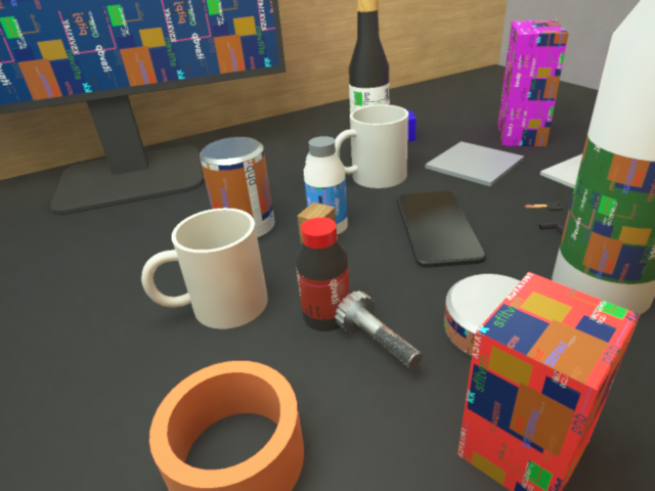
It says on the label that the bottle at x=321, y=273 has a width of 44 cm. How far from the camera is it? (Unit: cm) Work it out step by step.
44 cm can't be right, so I'll go by the picture.
Physical span ≈ 4.4 cm
Edge pixels: (297, 275), (348, 272)
Apparent span = √((348 − 297)² + (275 − 272)²) = 51 px
Focal length ≈ 480 px
Distance = focal length × physical span ÷ apparent span = 480 × 4.4 ÷ 51 = 41.4 cm
